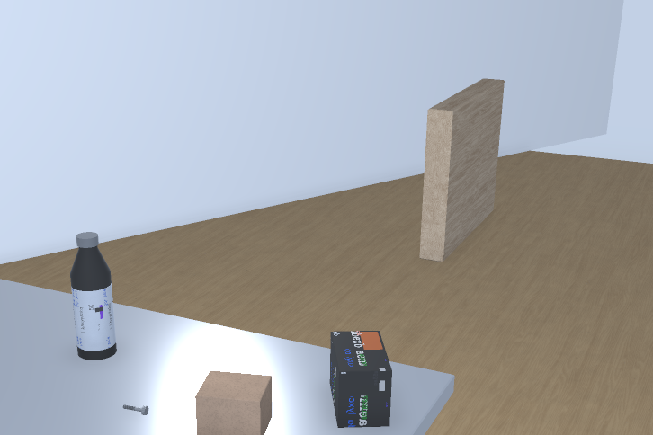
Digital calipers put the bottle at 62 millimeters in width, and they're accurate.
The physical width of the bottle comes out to 62 millimeters.
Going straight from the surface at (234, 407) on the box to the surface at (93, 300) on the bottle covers 350 millimeters.
